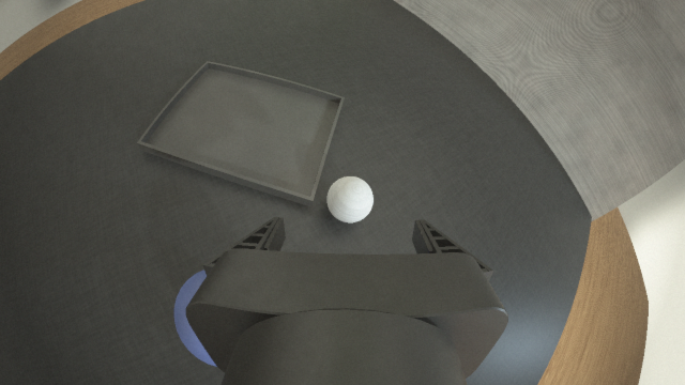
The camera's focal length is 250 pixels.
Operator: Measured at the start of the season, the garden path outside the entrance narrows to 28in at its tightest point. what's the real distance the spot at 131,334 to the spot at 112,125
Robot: 8.9in
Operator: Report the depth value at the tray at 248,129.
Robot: 9.4in
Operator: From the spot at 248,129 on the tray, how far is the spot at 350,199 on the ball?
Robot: 5.2in
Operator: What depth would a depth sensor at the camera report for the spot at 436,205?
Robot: 10.4in
